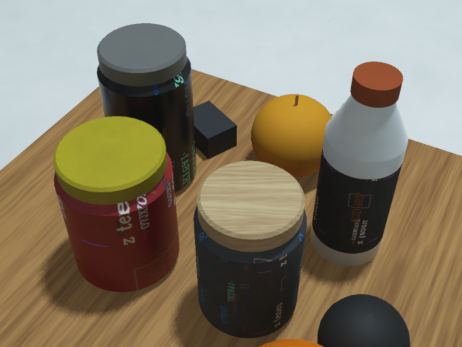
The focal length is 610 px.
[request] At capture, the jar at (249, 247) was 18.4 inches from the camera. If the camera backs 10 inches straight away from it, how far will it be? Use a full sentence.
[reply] That would be 28.4 inches.
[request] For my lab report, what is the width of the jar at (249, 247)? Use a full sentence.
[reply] The physical width of the jar at (249, 247) comes out to 3.5 inches.
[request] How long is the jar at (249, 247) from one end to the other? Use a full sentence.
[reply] The longest visible dimension of the jar at (249, 247) is 6.3 inches.
